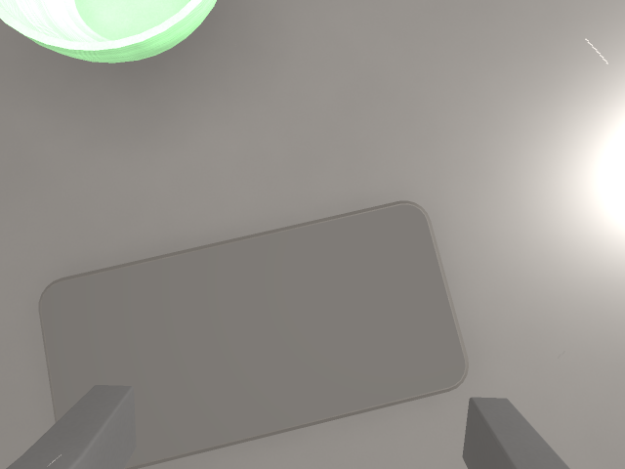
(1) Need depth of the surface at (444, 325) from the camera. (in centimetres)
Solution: Approximately 17.5 cm.
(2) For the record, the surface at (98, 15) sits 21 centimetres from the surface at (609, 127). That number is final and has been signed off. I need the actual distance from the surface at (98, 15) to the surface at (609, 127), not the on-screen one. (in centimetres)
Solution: 21 cm.
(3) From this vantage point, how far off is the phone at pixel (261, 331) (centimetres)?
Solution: Approximately 16.1 cm.
